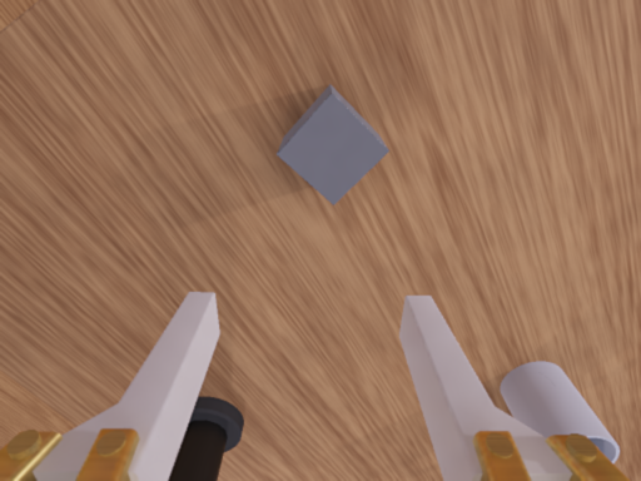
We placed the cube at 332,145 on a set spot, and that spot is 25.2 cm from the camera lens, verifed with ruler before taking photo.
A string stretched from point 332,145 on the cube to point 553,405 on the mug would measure 35.9 cm.
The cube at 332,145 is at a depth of 25.2 cm.
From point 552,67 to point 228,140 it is 26.3 cm.
